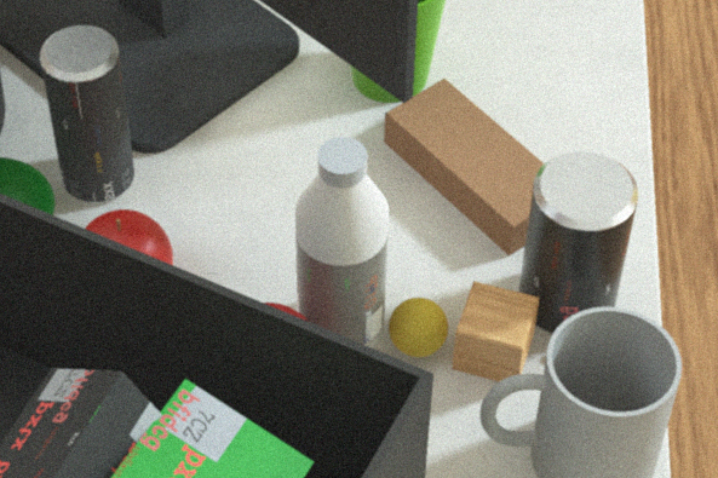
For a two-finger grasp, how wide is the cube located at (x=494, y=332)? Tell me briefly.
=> roughly 47 millimeters
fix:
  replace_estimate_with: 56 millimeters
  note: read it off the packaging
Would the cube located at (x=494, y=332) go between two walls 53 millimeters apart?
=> no
